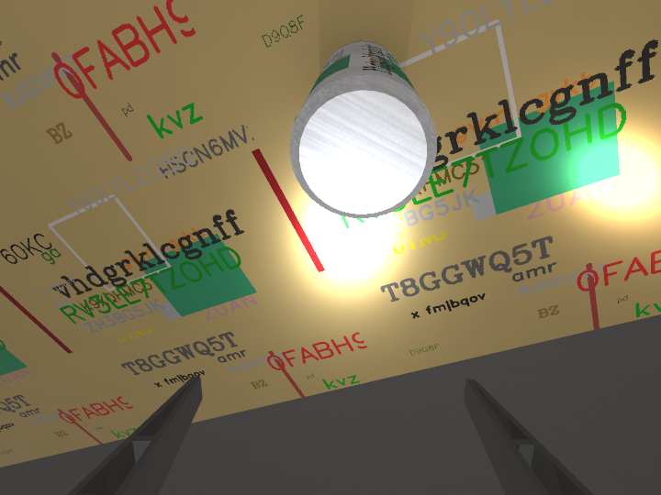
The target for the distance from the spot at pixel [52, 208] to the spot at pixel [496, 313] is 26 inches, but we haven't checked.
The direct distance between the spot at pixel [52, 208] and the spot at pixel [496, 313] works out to 15.1 inches.
